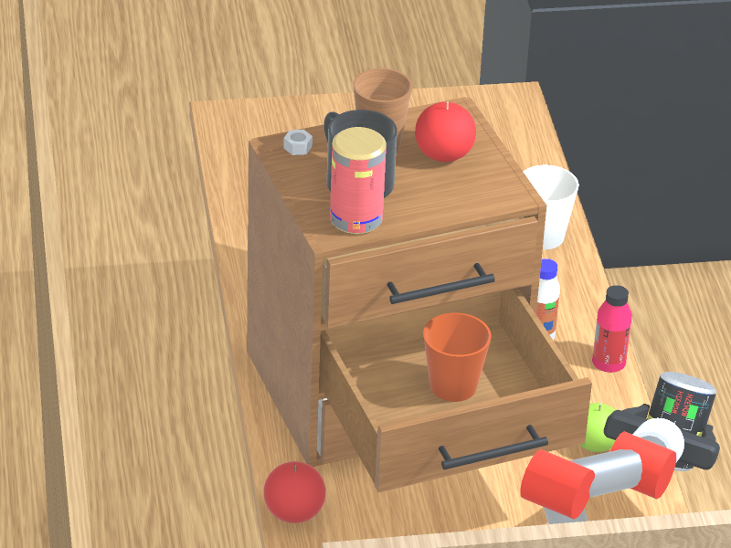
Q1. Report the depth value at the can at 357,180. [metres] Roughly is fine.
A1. It's about 3.2 m away.

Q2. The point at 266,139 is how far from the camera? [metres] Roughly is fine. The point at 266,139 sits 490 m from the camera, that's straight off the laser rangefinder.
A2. It looks closer to 3.4 m, so I'd double-check that 490 m.

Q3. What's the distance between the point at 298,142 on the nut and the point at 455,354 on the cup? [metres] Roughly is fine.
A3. About 0.3 m apart.

